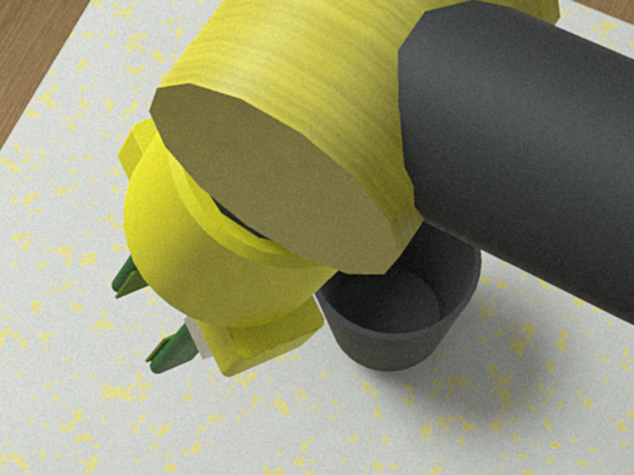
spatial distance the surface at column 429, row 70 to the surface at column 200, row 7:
603 millimeters
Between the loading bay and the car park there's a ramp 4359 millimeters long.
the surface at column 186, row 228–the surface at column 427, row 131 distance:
127 millimeters
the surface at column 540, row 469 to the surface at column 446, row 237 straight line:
124 millimeters
